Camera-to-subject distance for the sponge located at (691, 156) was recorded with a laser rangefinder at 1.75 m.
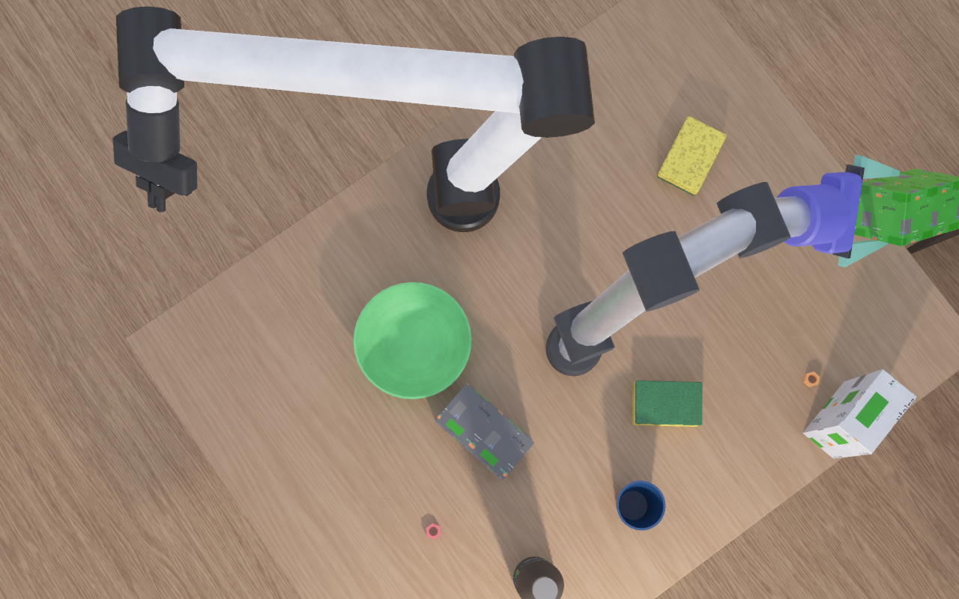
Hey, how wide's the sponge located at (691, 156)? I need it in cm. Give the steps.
Distance from the camera ≈ 175.0 cm (given)
Opposite edges: (672, 145), (711, 166)
Size in pixels = √((711 - 672)² + (166 - 145)²) = 44 px
Focal length ≈ 1200 px
Actual size = distance from the camera × size in pixels / focal length = 175.0 × 44 / 1200 = 6.4 cm
